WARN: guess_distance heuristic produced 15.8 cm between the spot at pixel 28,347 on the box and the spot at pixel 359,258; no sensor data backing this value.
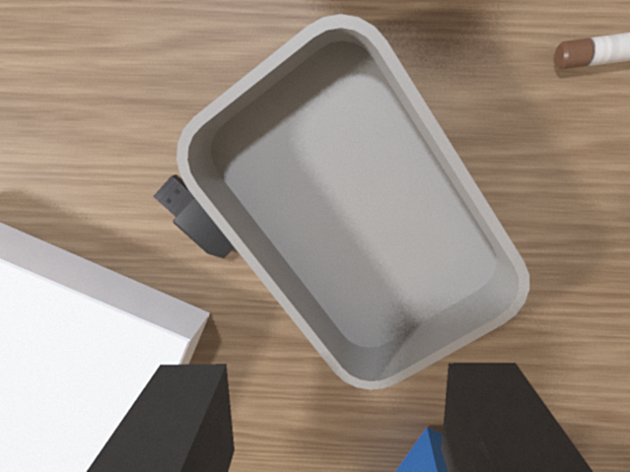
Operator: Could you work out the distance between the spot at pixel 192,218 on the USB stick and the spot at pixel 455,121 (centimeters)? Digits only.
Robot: 10.8
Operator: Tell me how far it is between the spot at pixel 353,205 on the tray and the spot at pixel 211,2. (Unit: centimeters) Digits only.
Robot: 9
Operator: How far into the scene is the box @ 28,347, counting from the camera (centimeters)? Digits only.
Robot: 17.2
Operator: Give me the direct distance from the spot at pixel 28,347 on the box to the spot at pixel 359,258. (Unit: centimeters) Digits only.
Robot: 13.7
